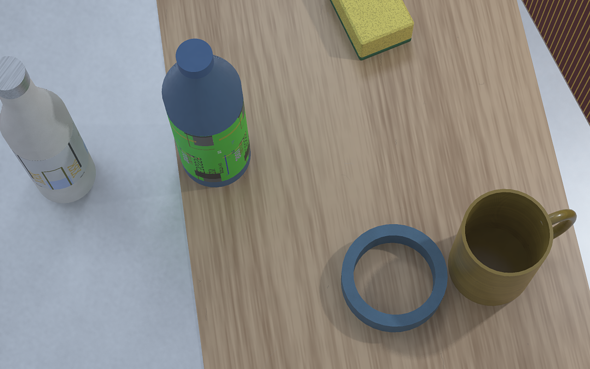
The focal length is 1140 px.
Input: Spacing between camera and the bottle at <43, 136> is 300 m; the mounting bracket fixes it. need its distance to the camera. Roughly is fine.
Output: That 300 m doesn't fit this picture. I'd estimate 0.98 m.
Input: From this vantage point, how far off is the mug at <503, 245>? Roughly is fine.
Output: 1.09 m
